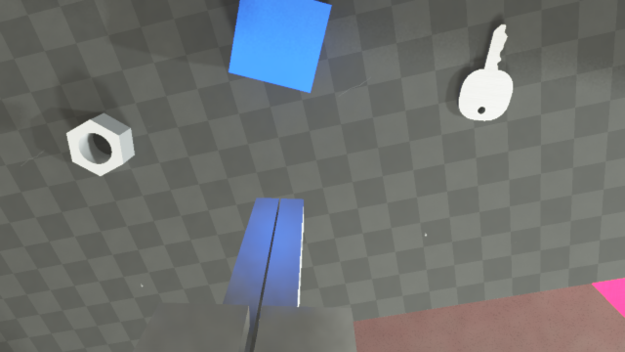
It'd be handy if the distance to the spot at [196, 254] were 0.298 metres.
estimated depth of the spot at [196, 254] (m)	0.235
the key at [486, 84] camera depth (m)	0.189
